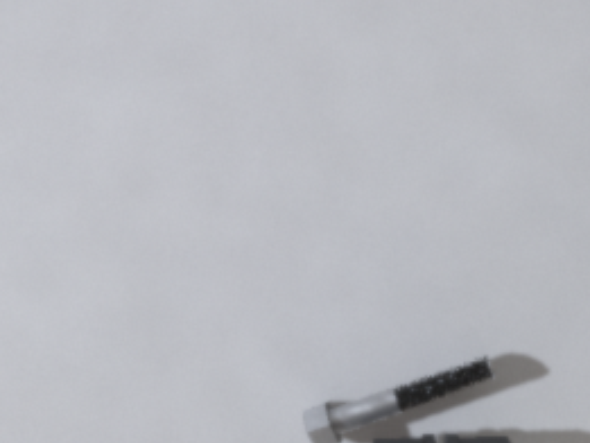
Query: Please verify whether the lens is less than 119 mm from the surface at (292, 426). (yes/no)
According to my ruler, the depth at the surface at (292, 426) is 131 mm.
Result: no
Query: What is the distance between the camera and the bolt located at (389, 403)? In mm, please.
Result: 125 mm
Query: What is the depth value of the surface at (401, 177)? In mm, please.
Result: 118 mm
